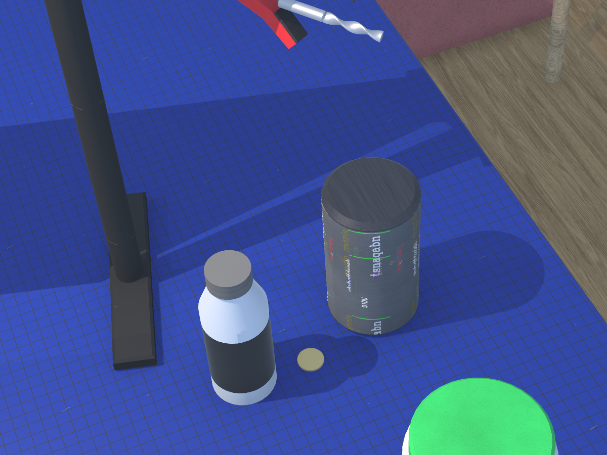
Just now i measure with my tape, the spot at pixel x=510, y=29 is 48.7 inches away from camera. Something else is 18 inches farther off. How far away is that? Going by the figure you gave, it's 66.7 inches.
